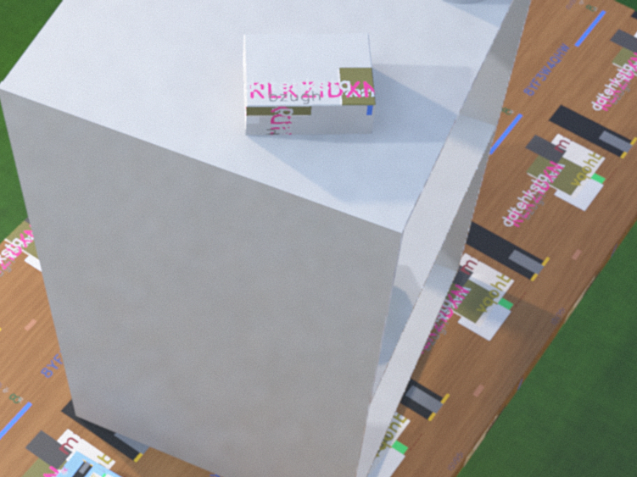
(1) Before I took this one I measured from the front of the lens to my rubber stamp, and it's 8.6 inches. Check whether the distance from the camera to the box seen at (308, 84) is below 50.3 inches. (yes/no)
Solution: yes
